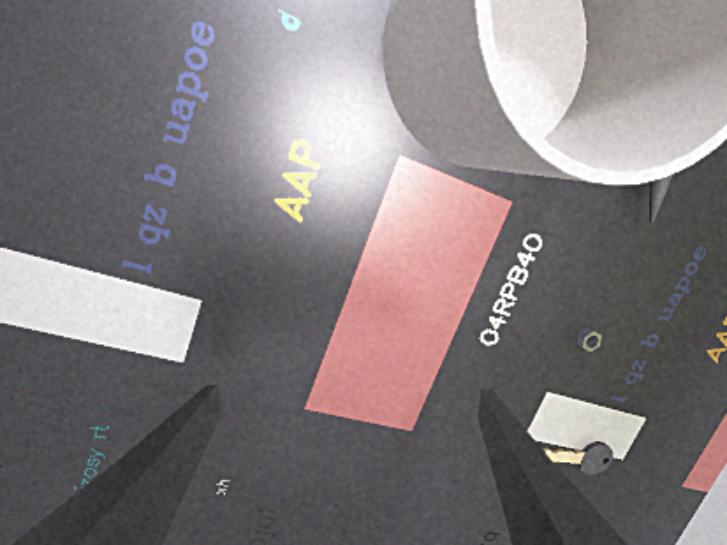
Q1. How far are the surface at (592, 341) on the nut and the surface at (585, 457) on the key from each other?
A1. about 7 cm

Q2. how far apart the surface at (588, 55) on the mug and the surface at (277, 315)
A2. about 16.1 cm

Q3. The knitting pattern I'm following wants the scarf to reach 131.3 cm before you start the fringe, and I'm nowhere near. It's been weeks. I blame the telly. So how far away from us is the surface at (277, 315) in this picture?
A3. about 18.5 cm

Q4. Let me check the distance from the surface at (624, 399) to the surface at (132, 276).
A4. about 24.7 cm

